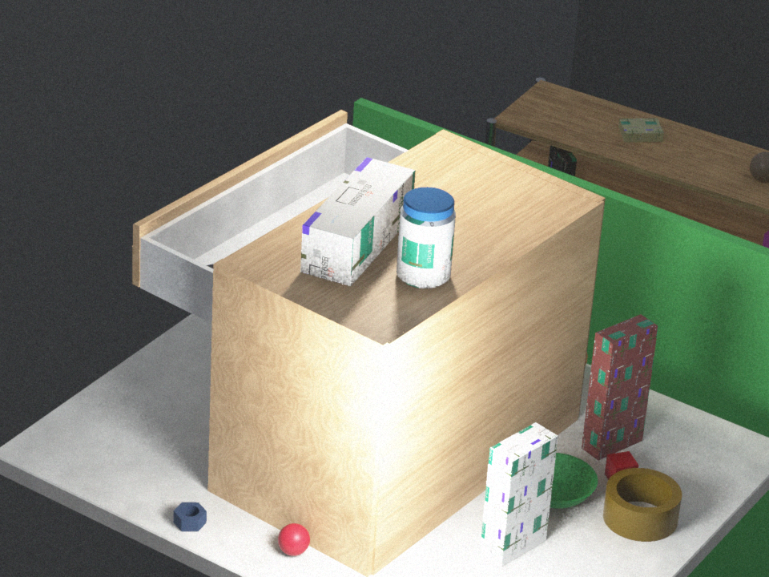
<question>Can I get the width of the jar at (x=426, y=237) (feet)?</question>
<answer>0.2</answer>
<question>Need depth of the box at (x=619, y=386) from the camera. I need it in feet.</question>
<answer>11.6</answer>
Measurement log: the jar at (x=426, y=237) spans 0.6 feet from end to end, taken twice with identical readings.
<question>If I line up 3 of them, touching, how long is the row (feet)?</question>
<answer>1.8</answer>
